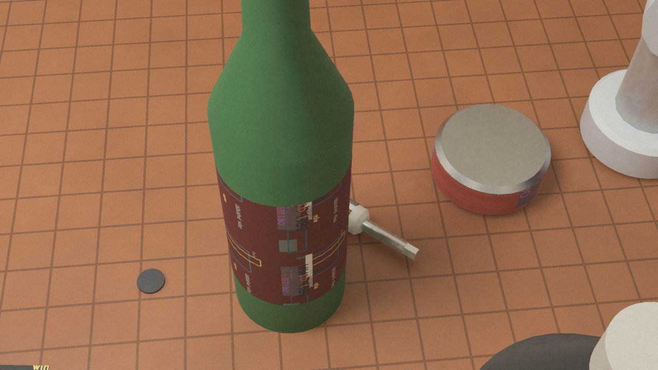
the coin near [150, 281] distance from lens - 58 cm
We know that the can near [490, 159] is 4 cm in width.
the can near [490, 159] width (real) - 4 cm
